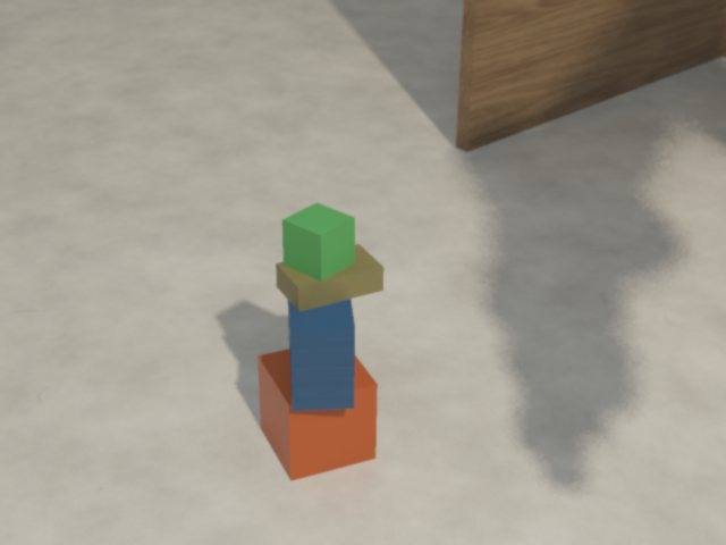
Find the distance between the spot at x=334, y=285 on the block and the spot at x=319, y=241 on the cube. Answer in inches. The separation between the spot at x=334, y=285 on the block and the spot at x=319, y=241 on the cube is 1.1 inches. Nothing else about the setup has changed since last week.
1.1 inches
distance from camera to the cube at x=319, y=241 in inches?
22.8 inches
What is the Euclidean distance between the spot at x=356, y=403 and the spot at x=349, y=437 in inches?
0.9 inches
